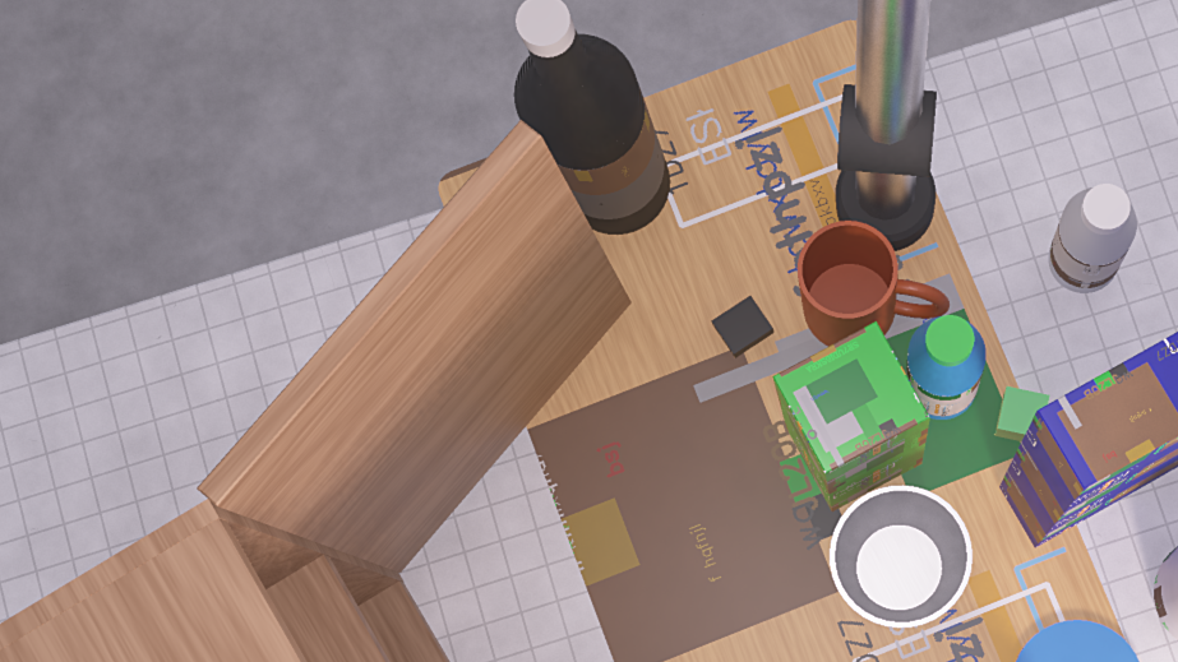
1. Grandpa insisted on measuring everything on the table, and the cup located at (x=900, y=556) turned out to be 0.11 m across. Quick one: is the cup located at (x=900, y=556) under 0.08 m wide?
No
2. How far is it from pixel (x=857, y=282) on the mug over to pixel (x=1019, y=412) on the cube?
About 0.18 m
